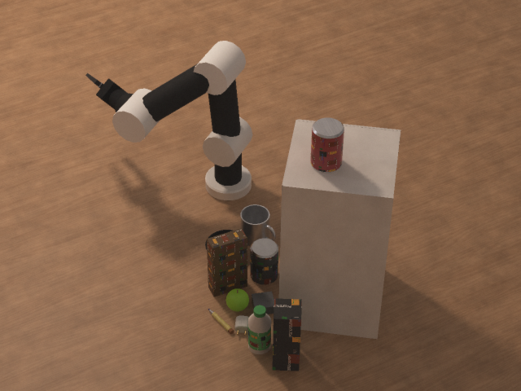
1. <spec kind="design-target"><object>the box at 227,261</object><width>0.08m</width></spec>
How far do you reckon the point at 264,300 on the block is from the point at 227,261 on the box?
roughly 0.14m
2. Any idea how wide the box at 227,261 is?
roughly 0.11m
